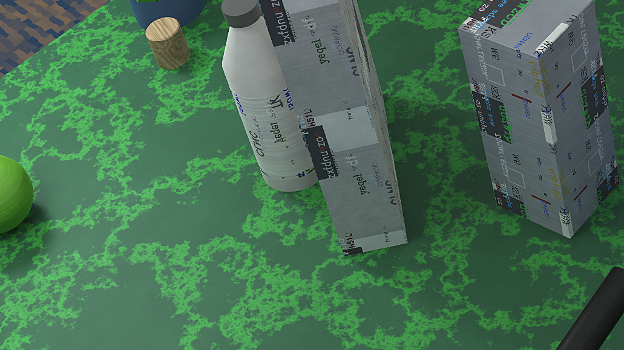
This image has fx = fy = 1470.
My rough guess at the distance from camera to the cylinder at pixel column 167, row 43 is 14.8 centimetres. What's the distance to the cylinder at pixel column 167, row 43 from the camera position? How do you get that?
Physical size ≈ 5.0 cm
Edge pixels: (158, 19), (177, 67)
Apparent size = √((177 - 158)² + (67 - 19)²) = 52 px
Distance from the camera = focal length × physical size / apparent size = 1470 × 5.0 / 52 = 141.3 cm
